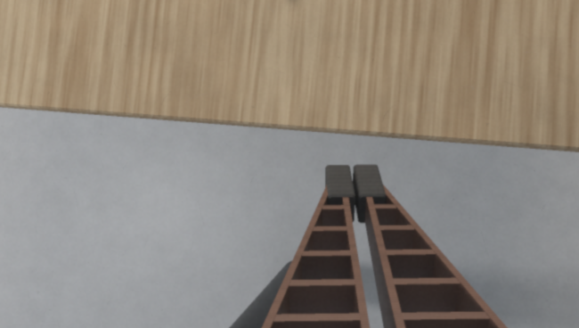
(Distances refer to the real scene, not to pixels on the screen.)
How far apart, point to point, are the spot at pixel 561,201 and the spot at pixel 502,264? About 22 centimeters, straight-line.
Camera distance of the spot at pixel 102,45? The depth is 45 centimeters.
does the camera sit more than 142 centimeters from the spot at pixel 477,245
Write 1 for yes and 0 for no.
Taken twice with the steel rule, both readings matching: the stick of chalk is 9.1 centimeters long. 0.
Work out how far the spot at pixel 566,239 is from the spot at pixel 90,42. Somewhere around 119 centimeters.
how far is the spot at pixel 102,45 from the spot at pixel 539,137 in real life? 41 centimeters or so.
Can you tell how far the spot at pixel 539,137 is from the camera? Roughly 38 centimeters from the viewpoint.
